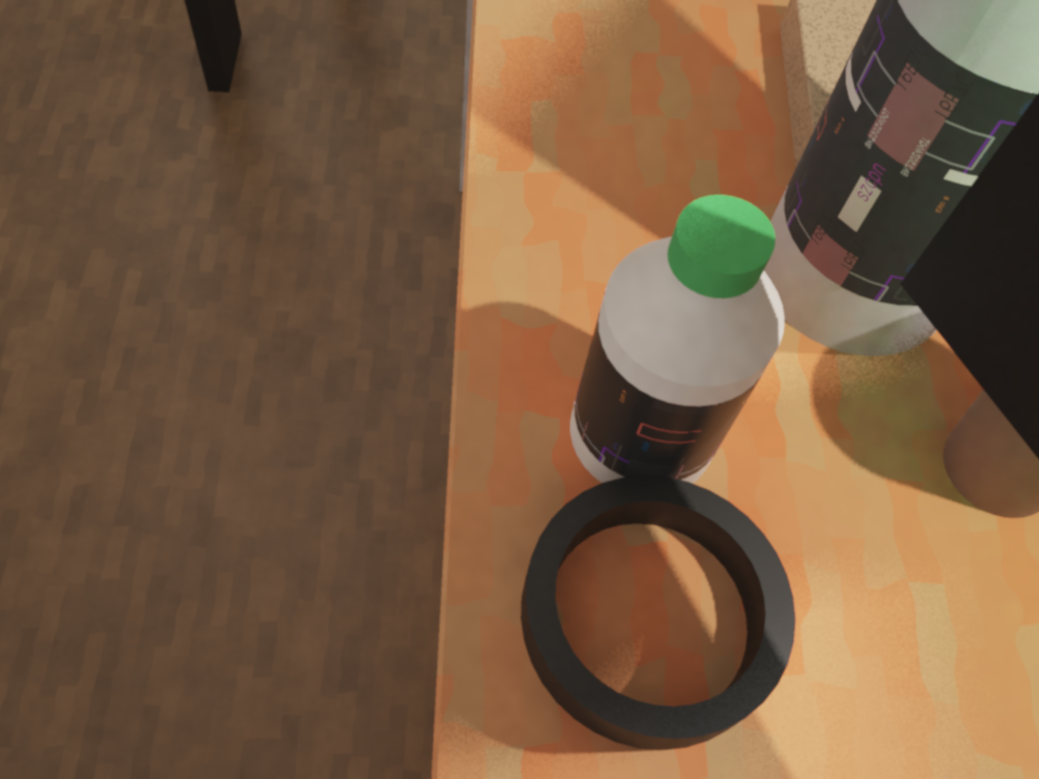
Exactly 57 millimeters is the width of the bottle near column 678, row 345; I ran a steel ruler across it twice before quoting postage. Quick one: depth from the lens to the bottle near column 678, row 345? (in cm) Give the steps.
True span ≈ 5.7 cm (your figure)
Edge pixels: (598, 319), (765, 367)
Span in pixels = √((765 − 598)² + (367 − 319)²) = 174 px
Focal length ≈ 990 px
Depth = focal length × true span ÷ span in pixels = 990 × 5.7 ÷ 174 = 32.4 cm
